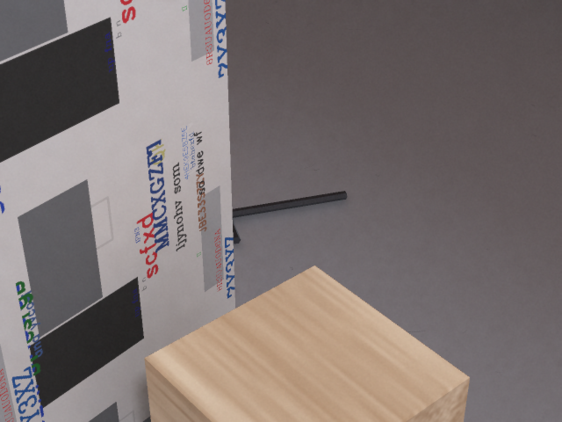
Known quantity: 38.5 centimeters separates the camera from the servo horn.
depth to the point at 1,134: 23 centimeters
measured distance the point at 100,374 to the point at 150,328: 2 centimeters
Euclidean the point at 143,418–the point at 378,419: 9.9 centimeters
